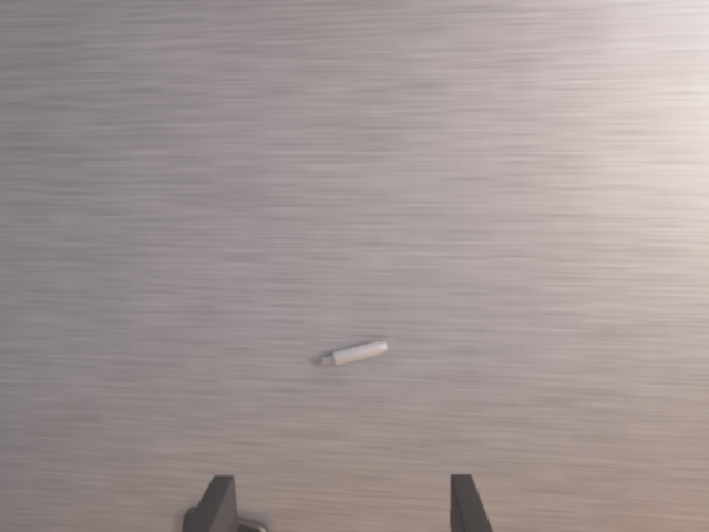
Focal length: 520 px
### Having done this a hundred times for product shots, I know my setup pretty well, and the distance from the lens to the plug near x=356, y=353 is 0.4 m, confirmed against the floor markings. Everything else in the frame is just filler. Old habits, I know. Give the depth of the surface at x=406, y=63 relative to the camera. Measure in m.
0.372 m.

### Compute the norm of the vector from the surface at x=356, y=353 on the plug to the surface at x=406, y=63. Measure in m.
0.217 m.

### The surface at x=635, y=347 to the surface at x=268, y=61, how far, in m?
0.345 m.

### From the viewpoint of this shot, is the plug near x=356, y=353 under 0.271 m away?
No.

